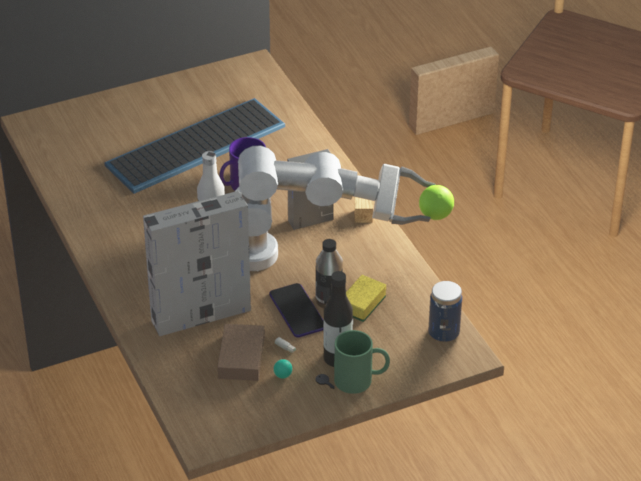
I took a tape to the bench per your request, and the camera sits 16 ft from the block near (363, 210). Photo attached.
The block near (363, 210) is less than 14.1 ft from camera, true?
No.
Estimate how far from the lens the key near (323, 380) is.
14.6 ft.
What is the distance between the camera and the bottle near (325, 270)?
15 ft.
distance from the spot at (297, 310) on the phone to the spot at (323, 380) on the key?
0.8 ft.
